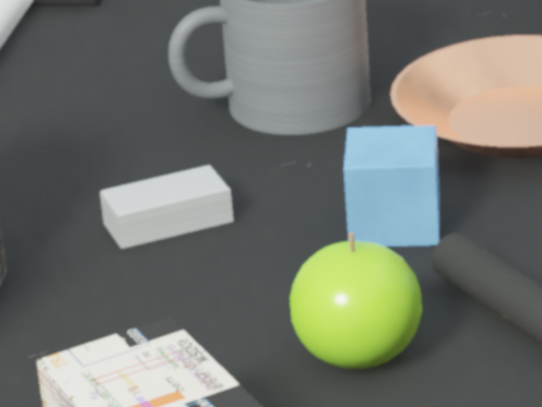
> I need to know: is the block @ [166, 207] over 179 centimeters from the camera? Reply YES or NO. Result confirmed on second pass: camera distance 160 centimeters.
NO
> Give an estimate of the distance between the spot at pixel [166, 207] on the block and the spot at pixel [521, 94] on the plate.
About 31 centimeters
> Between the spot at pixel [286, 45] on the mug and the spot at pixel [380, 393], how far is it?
About 36 centimeters
